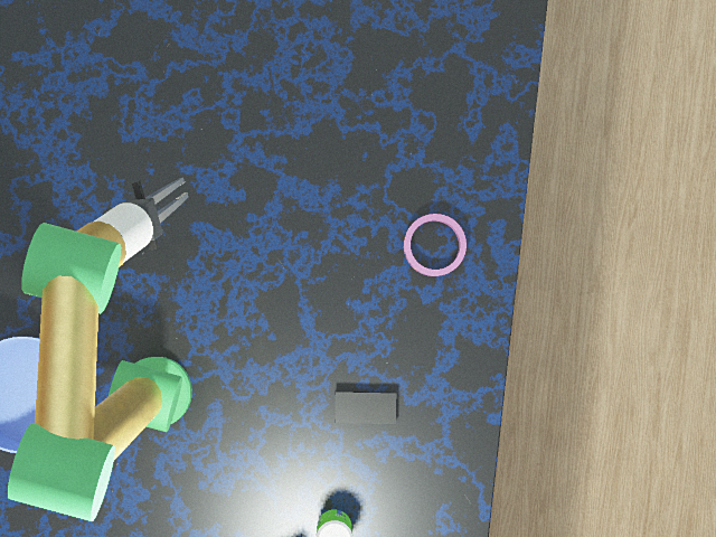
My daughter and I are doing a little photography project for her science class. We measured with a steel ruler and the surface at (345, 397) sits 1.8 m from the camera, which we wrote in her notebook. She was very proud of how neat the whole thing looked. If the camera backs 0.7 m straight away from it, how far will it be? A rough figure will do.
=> 2.5 m
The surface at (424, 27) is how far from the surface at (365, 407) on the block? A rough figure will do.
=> 0.5 m
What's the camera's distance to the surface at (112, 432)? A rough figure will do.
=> 1.4 m
